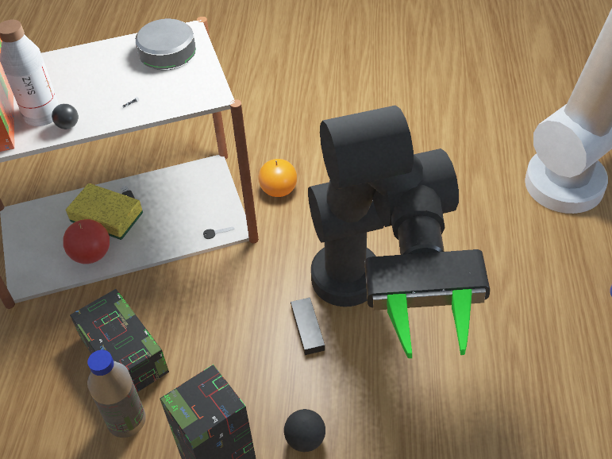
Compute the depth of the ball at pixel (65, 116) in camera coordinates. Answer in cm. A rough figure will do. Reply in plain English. Measured from the camera, the ball at pixel (65, 116) is 106 cm away.
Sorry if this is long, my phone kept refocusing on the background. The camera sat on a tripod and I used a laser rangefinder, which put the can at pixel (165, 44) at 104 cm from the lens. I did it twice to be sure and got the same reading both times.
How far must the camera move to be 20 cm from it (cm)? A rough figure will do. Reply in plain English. That comes to 84 cm.
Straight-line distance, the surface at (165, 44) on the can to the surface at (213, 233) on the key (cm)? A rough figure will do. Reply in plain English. The 3D distance between the surface at (165, 44) on the can and the surface at (213, 233) on the key comes to 31 cm.
